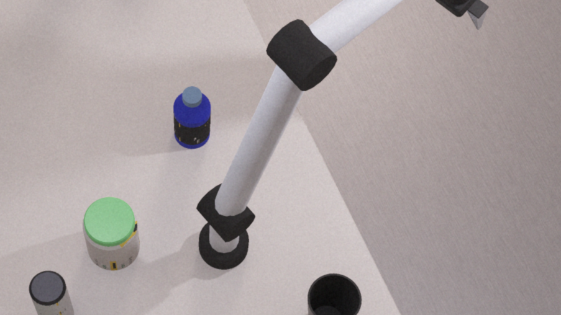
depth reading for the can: 169 centimeters
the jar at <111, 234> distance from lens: 175 centimeters
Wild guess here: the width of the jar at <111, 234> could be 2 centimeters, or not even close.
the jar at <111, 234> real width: 8 centimeters
